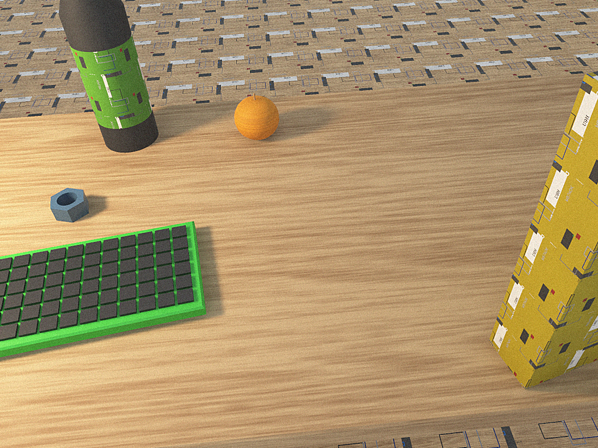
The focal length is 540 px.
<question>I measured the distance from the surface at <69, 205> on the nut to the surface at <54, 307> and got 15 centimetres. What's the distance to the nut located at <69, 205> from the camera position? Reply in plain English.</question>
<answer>64 centimetres from the camera.</answer>
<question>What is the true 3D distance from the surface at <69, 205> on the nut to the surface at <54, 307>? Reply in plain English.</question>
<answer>You said it's 15 centimetres.</answer>
